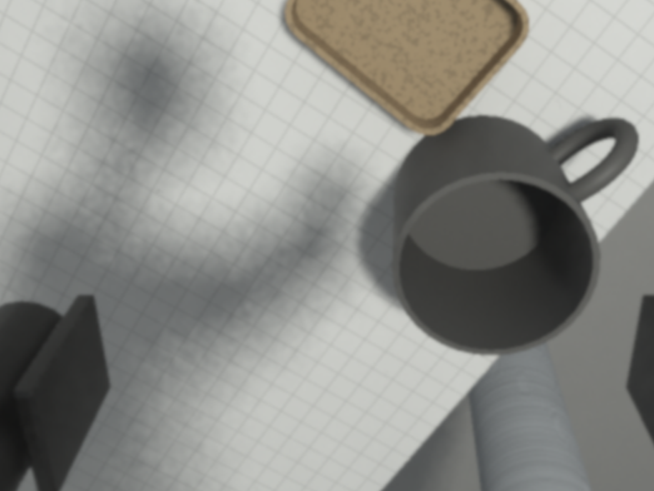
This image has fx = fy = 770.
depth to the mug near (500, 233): 405 mm
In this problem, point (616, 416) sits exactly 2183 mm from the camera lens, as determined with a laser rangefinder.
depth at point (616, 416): 2183 mm
